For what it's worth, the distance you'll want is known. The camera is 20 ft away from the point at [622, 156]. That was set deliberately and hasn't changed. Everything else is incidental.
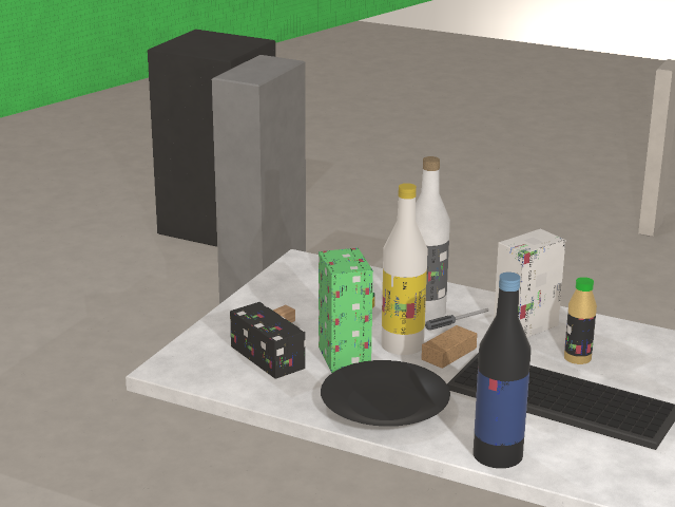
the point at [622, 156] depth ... 20 ft
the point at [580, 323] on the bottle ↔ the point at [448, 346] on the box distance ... 0.9 ft
